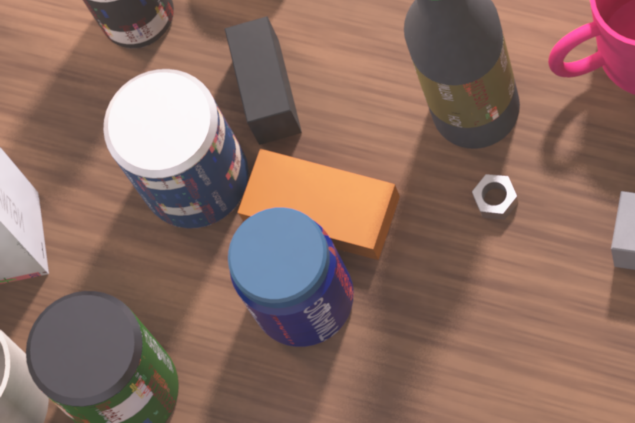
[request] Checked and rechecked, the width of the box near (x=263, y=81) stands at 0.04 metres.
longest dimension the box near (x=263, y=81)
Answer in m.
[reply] It's 0.1 metres long.
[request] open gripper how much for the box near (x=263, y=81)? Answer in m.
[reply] No need to estimate: it's 0.04 metres.
